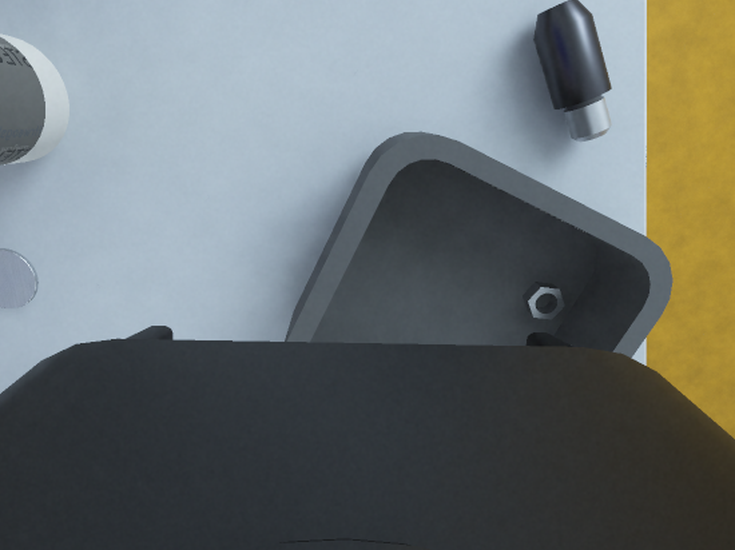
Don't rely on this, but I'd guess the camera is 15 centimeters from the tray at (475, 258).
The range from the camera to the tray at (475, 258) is 19.7 centimeters.
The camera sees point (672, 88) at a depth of 108.1 centimeters.
